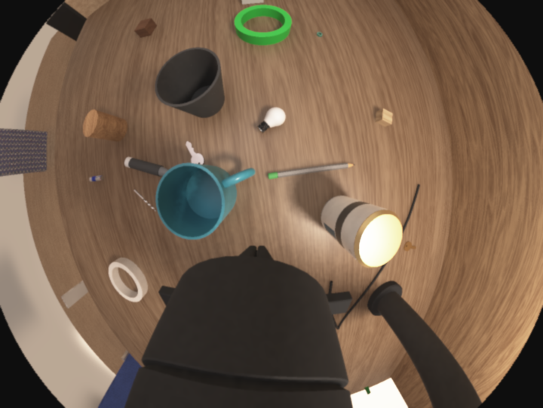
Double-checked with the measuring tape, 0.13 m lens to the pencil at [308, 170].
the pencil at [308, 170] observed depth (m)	0.13
